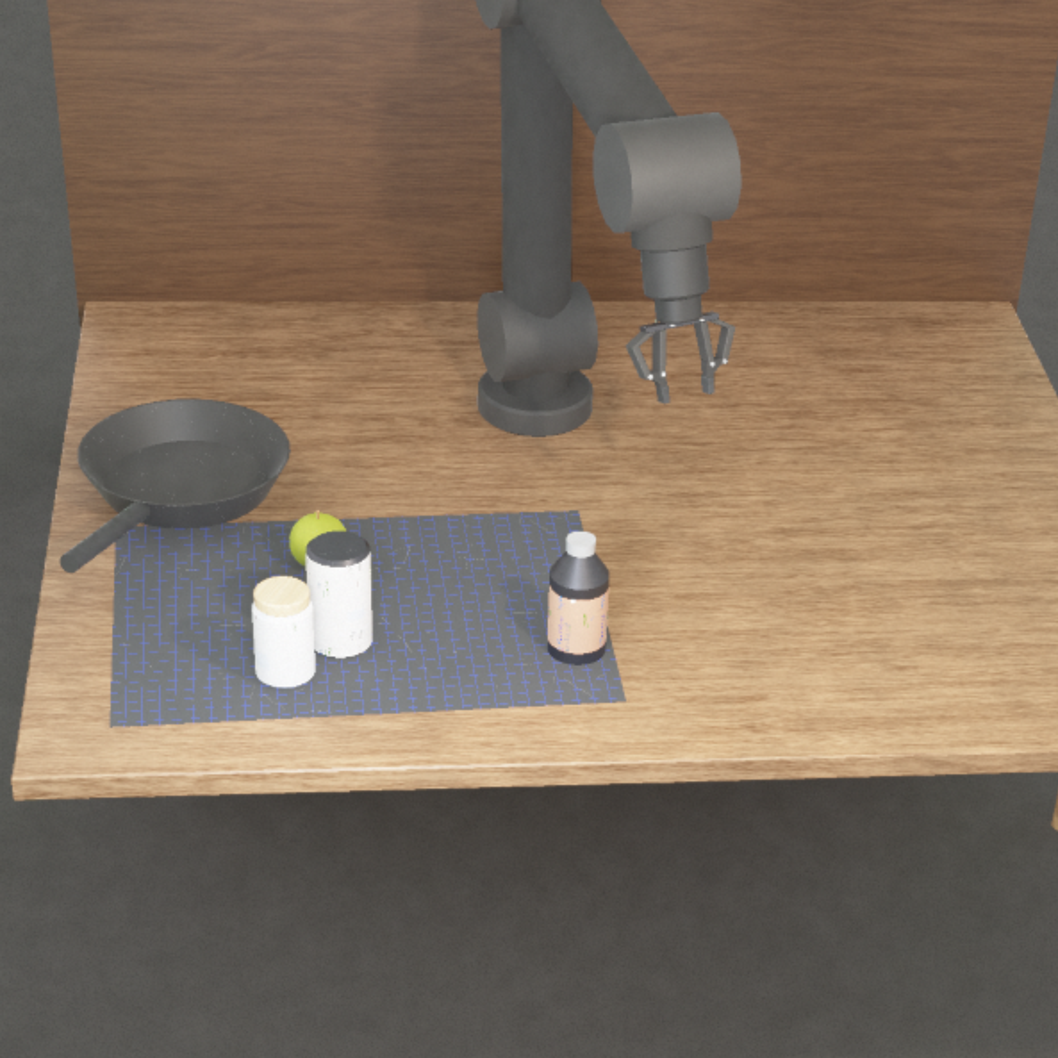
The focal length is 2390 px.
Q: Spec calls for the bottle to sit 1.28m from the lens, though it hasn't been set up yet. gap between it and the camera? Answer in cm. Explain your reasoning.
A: Real size ≈ 14.5 cm
Edge pixels: (575, 664), (582, 532)
Apparent size = √((582 - 575)² + (664 - 532)²) = 132 px
Distance = focal length · real size / apparent size = 2390 · 14.5 / 132 = 262.5 cm
